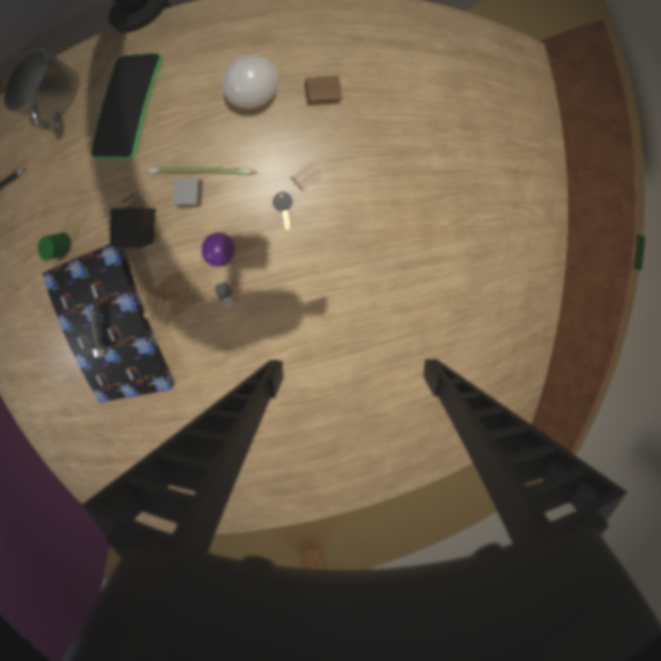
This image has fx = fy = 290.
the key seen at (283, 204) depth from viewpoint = 33.2 cm
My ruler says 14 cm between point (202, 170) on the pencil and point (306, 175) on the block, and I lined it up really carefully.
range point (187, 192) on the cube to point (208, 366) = 26.4 cm
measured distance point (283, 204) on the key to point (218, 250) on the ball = 10.9 cm
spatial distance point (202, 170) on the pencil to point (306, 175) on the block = 14 cm
